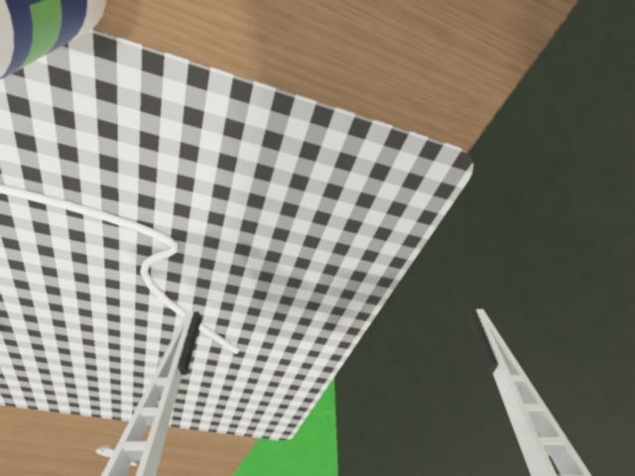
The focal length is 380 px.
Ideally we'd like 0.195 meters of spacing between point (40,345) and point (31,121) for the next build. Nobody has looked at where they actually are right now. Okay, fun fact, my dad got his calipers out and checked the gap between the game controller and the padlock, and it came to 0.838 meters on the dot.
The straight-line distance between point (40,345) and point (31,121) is 0.176 meters.
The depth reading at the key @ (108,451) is 0.379 meters.
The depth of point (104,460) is 0.402 meters.
